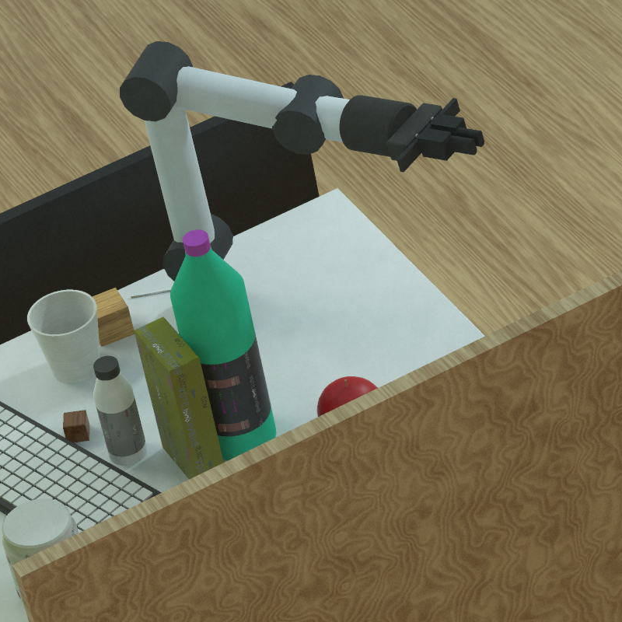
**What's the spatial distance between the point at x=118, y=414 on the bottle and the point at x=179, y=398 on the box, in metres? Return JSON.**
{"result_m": 0.12}

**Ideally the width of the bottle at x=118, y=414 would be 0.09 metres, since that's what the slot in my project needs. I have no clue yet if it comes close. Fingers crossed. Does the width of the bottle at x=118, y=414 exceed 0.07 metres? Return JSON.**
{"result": false}

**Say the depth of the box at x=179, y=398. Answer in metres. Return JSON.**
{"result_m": 3.92}

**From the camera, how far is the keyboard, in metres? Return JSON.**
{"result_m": 4.09}

